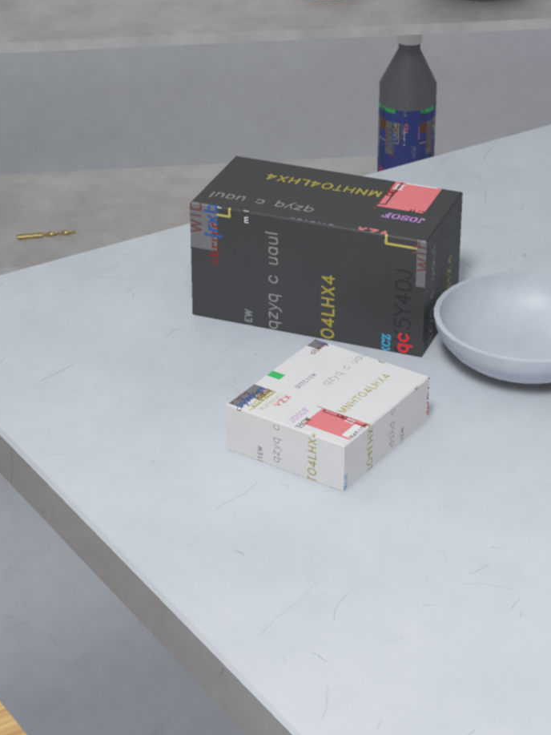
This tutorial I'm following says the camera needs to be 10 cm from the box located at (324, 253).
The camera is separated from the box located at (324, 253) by 112.6 cm.
